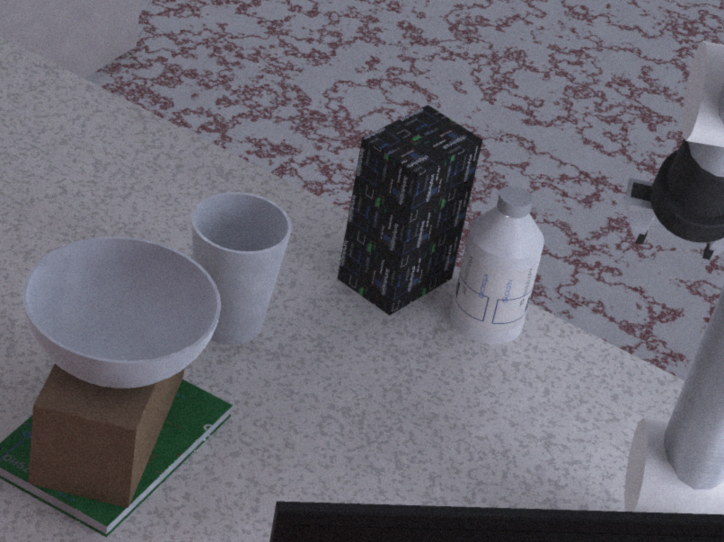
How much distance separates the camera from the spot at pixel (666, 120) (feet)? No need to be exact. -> 12 ft
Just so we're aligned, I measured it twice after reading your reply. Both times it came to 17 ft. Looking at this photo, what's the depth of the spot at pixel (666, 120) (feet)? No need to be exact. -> 17 ft
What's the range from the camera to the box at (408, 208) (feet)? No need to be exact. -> 8 ft
